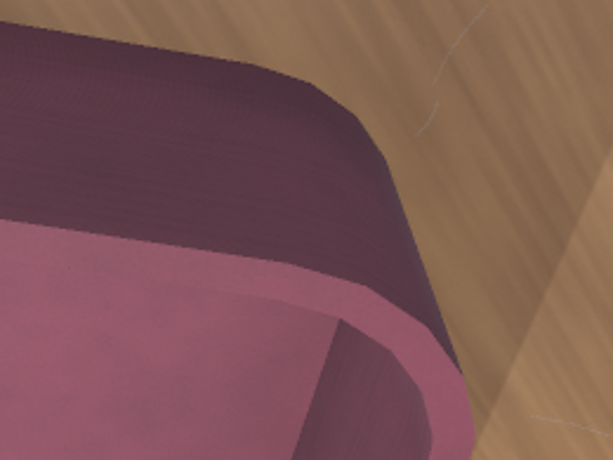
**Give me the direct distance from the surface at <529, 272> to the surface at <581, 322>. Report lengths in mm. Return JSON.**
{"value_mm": 24}

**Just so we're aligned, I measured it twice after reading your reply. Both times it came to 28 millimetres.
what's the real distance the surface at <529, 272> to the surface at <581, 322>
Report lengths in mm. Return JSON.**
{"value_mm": 28}

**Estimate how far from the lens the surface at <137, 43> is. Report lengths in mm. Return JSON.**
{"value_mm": 283}

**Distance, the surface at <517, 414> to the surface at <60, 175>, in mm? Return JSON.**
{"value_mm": 212}

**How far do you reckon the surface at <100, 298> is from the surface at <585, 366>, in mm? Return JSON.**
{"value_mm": 161}

